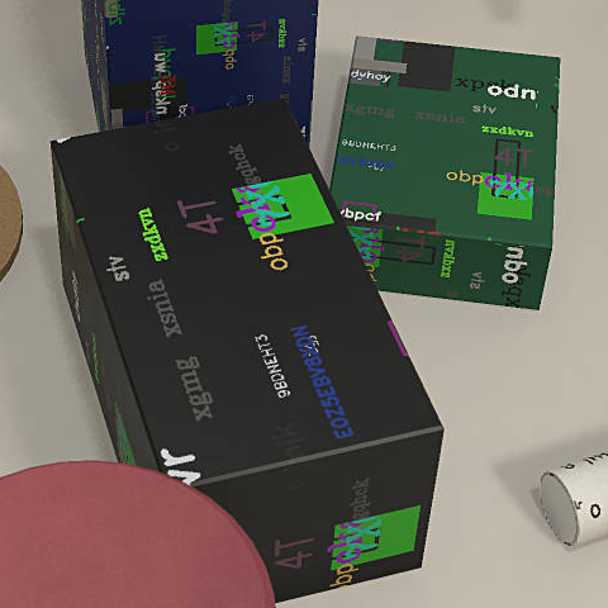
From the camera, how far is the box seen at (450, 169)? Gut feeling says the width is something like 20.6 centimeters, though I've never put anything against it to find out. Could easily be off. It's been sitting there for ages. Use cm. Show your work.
Physical span ≈ 6.7 cm
Edge pixels: (335, 161), (554, 184)
Span in pixels = √((554 - 335)² + (184 - 161)²) = 220 px
Focal length ≈ 1700 px
Depth = focal length × physical span / span in pixels = 1700 × 6.7 / 220 = 51.8 cm
